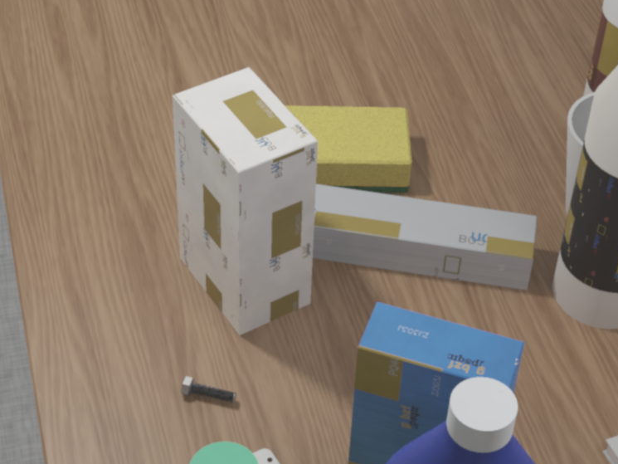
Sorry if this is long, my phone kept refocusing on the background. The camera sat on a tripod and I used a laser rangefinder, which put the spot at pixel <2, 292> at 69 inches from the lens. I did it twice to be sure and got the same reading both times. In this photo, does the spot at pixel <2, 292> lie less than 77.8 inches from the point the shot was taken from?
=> yes
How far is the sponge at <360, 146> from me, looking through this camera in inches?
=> 36.4
